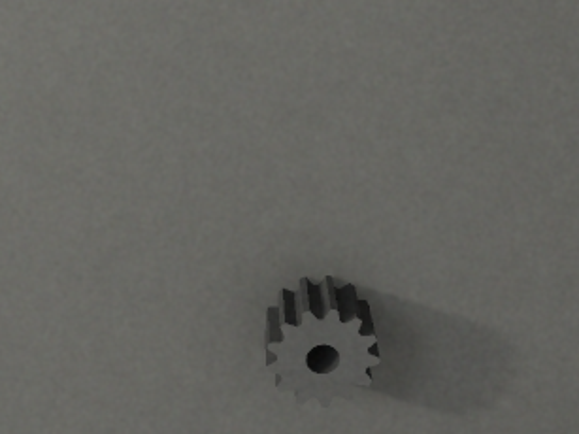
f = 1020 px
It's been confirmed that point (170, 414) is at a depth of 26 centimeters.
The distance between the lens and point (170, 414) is 26 centimeters.
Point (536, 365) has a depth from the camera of 25.8 centimeters.
